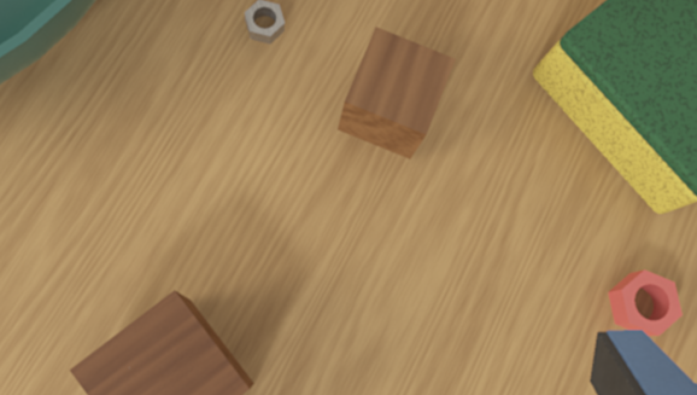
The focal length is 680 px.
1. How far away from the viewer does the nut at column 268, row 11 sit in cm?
Approximately 24.8 centimetres
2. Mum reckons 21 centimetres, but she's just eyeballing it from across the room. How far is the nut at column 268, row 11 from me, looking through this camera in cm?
Approximately 24.8 centimetres
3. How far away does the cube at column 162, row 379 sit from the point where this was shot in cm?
Approximately 18.6 centimetres
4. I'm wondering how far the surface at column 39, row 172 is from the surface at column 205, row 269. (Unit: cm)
Approximately 6.6 centimetres
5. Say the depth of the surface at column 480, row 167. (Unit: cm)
Approximately 24.6 centimetres
